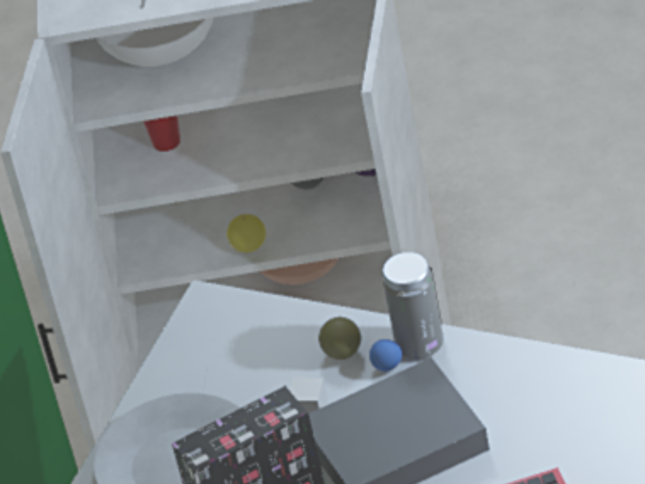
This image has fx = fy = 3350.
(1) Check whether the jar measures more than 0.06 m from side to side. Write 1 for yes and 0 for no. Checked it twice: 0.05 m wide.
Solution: 0
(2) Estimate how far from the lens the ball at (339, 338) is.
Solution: 3.43 m
